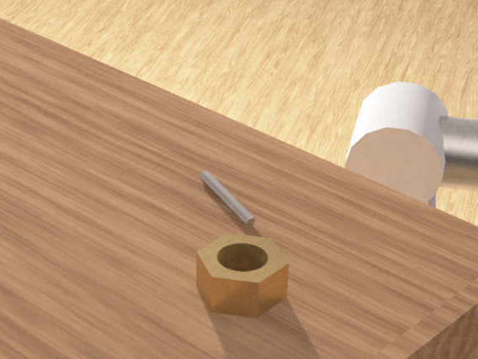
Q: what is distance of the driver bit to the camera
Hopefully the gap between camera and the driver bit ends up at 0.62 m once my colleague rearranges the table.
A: Roughly 0.562 m from the viewpoint.
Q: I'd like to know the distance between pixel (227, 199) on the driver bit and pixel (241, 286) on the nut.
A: Just about 0.083 m.
